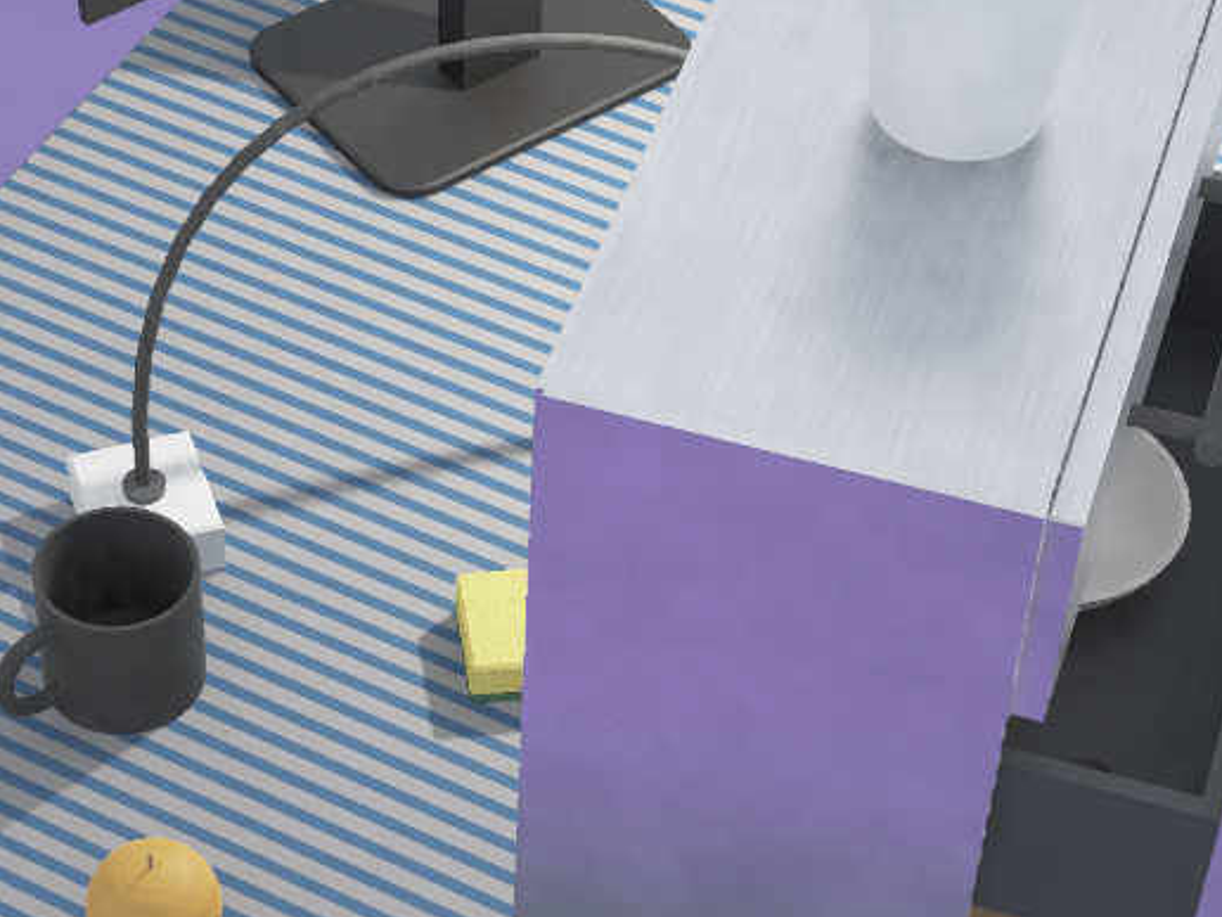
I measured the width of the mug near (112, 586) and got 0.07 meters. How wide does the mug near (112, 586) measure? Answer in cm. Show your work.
Actual size ≈ 7.0 cm (as stated)
There's nothing to calculate: the width is 7.0 cm.
